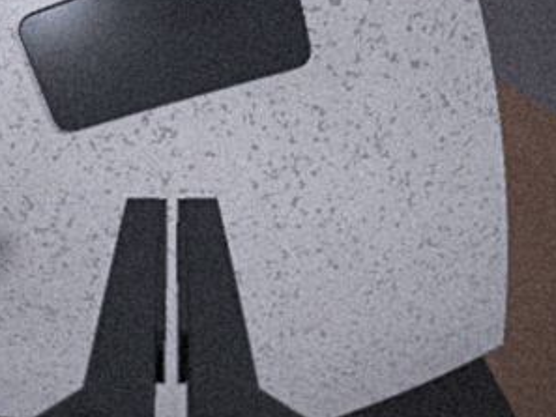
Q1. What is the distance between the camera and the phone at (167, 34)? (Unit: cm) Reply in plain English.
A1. The phone at (167, 34) sits 21.9 cm from the camera.

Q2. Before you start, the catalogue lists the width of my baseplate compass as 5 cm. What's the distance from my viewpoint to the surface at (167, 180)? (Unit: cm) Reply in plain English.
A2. The distance between the lens and the surface at (167, 180) is 27.1 cm.

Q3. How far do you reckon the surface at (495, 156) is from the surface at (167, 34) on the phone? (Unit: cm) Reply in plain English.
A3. The segment joining the surface at (167, 34) on the phone and the surface at (495, 156) has a length of 23.7 cm.

